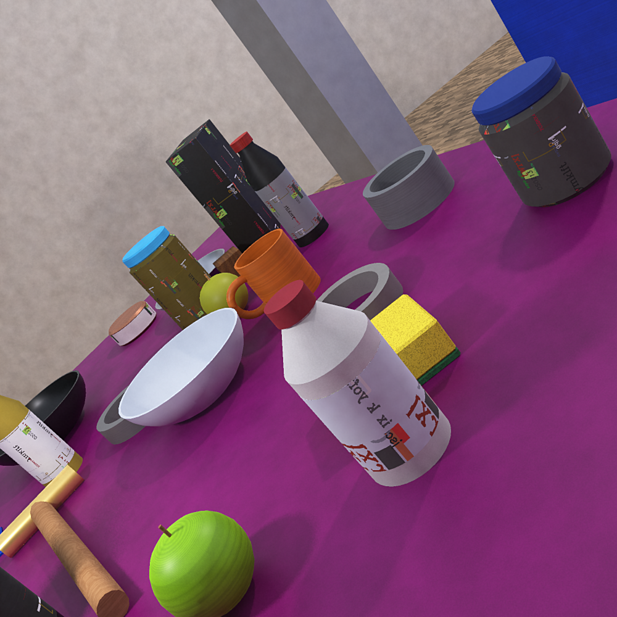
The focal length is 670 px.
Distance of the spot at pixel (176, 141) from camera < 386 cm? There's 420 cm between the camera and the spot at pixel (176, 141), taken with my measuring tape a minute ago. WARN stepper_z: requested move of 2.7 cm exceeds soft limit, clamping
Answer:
No
